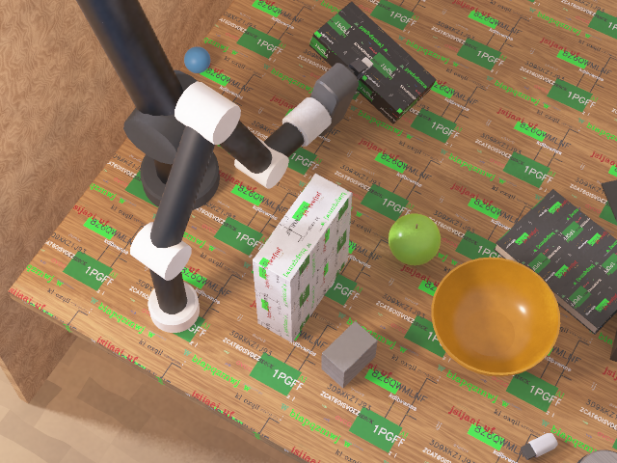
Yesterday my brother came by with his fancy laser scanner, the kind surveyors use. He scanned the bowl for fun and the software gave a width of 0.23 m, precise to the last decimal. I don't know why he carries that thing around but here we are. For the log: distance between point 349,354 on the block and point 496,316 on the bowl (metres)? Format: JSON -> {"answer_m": 0.31}
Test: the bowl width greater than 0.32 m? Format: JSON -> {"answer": false}
